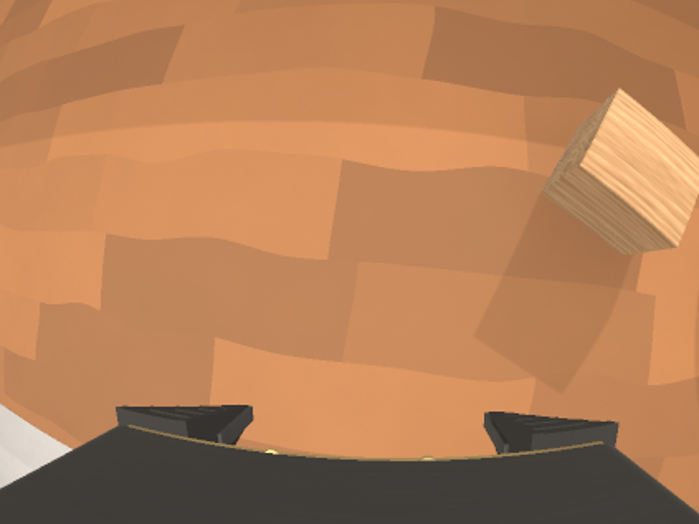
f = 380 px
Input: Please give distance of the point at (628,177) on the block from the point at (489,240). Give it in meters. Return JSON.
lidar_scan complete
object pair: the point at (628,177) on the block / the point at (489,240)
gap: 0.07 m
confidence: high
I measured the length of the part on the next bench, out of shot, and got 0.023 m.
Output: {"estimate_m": 0.07}
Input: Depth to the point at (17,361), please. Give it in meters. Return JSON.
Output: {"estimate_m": 0.215}
